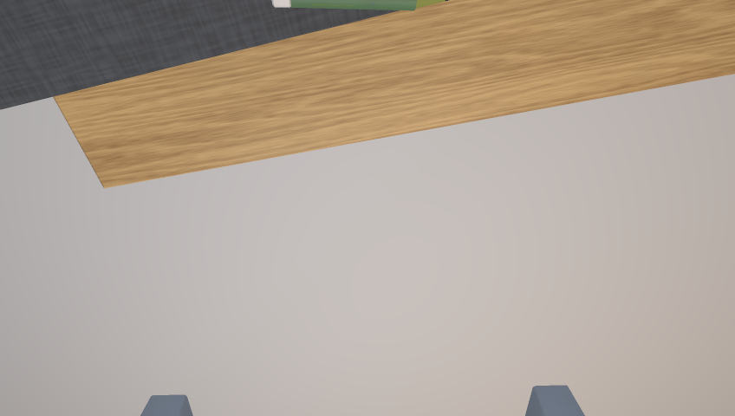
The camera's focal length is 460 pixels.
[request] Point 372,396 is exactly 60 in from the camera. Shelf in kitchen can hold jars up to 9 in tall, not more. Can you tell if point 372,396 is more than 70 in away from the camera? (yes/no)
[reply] No
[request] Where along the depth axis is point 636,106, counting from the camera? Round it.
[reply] 40 in
